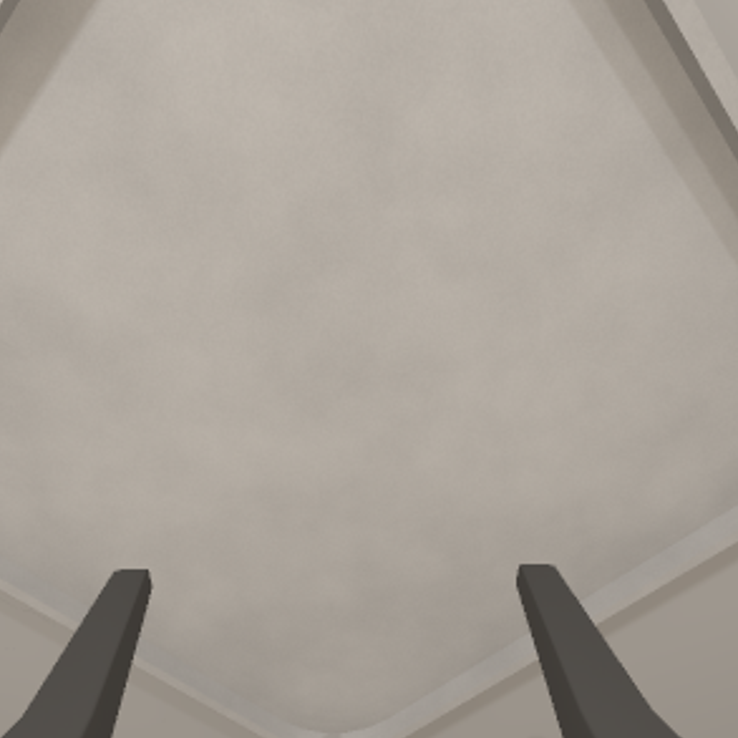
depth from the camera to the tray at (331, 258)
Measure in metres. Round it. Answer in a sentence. The depth at the tray at (331, 258) is 0.18 m.
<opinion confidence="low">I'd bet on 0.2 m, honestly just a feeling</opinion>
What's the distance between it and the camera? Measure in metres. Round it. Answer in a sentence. The range from the camera to the tray at (331, 258) is 0.18 m.
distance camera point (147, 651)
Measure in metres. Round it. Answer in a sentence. The camera sees point (147, 651) at a depth of 0.23 m.
